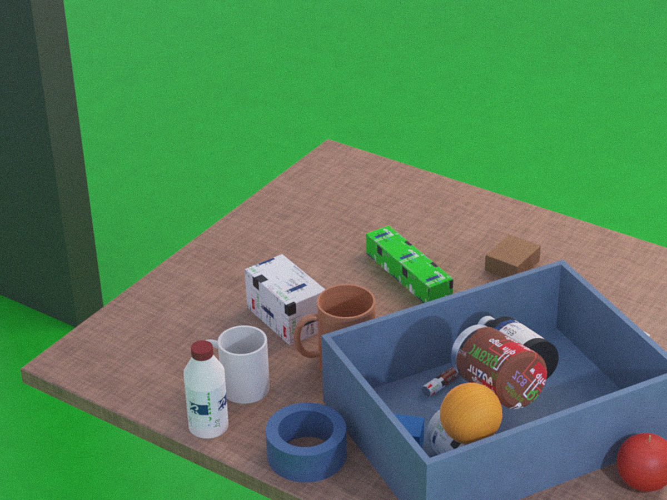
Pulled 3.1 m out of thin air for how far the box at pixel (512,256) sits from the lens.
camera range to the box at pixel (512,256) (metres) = 2.4
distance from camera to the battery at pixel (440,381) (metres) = 2.1
